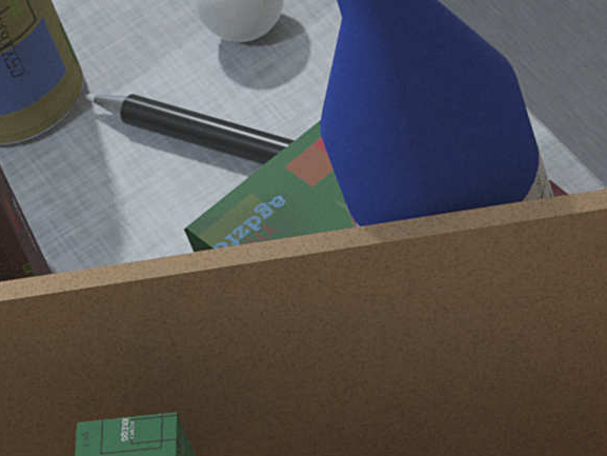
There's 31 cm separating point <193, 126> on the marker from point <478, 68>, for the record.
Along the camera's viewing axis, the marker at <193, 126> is 138 cm out.
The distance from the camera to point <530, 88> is 235 cm.
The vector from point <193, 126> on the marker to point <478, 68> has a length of 31 cm.
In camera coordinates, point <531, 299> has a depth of 111 cm.
